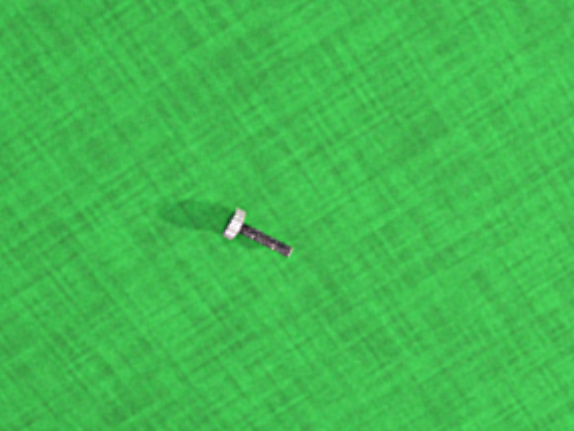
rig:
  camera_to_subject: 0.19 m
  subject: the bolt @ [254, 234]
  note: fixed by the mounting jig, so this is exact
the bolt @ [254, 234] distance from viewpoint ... 0.19 m
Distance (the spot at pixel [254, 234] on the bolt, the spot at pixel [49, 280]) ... 0.037 m
